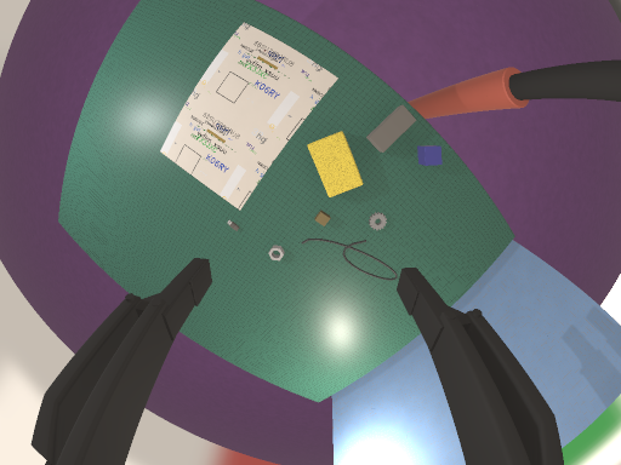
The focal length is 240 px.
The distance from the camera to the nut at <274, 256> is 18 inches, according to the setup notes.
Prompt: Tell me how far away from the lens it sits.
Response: I'll go with the given 18 inches.

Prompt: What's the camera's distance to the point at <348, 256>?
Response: It's 18.1 inches away.

